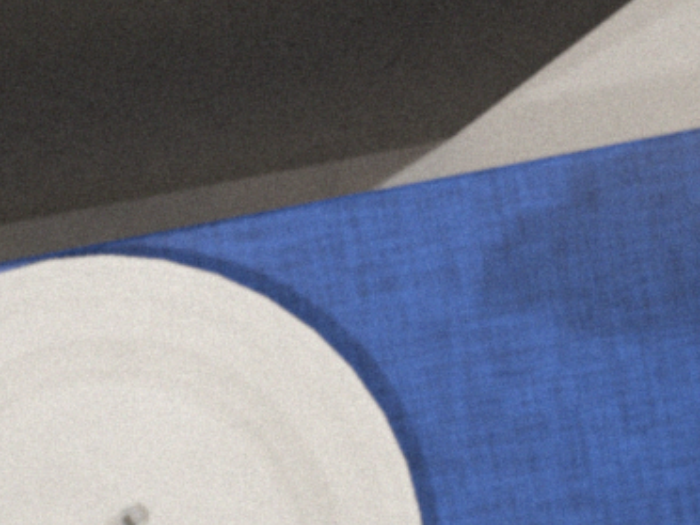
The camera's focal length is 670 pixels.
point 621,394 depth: 31 cm
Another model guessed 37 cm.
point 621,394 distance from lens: 31 cm
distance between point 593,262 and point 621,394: 6 cm
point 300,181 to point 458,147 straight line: 23 cm
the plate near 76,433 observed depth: 28 cm
